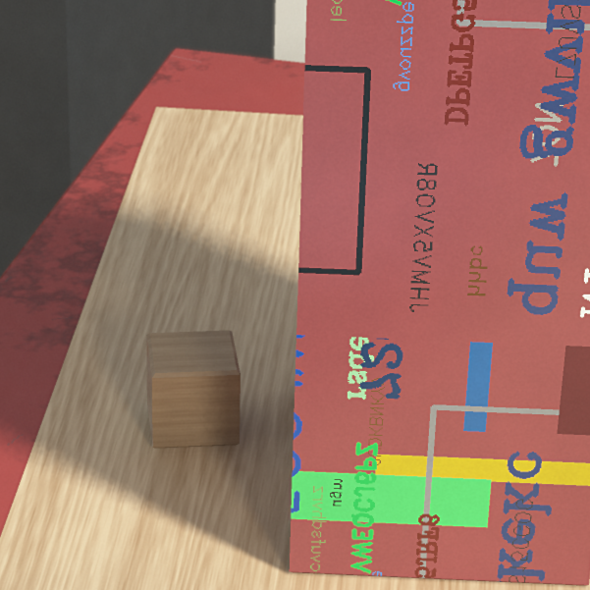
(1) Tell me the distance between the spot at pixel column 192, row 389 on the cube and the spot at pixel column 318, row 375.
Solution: About 2.7 inches.
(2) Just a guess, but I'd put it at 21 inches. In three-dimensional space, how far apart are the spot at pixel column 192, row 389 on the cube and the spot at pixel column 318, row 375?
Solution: About 2.7 inches.
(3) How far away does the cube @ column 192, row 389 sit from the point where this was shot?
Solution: About 20.7 inches.
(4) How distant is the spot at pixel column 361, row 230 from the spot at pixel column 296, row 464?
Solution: About 2.3 inches.
